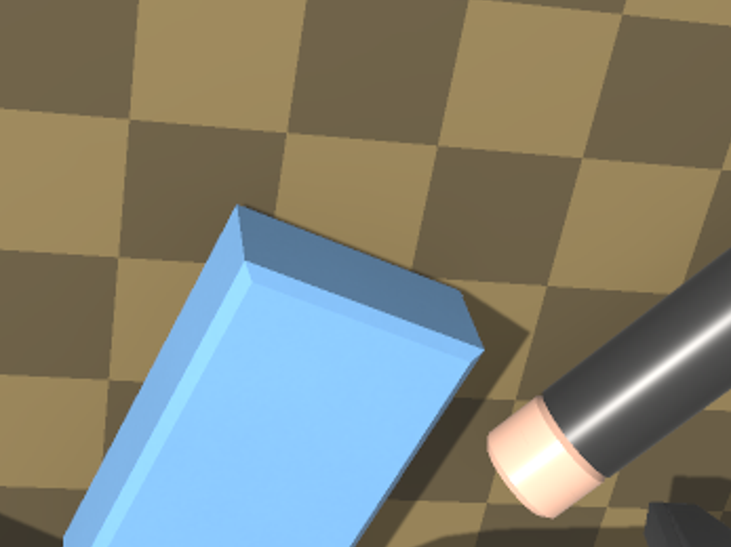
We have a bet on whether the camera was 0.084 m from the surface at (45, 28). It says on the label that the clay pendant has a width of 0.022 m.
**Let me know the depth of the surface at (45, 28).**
Roughly 0.127 m.

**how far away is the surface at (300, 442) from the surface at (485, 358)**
Roughly 0.03 m.

